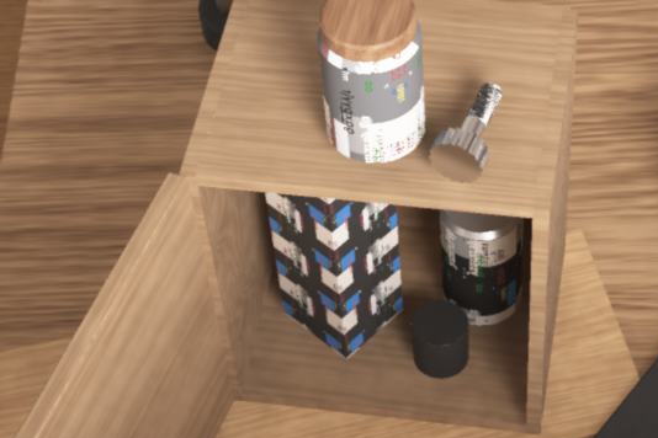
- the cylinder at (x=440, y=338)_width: 43 mm
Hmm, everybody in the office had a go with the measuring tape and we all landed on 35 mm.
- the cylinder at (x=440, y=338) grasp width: 35 mm
